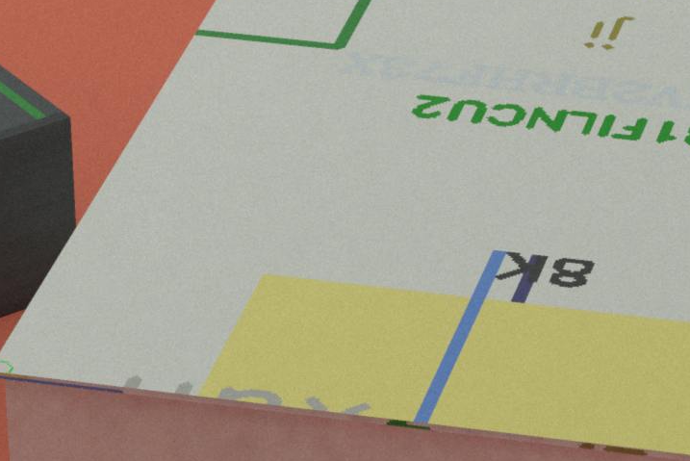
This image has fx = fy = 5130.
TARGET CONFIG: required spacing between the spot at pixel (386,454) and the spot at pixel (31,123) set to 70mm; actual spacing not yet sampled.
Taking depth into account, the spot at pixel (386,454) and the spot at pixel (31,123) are 90mm apart.
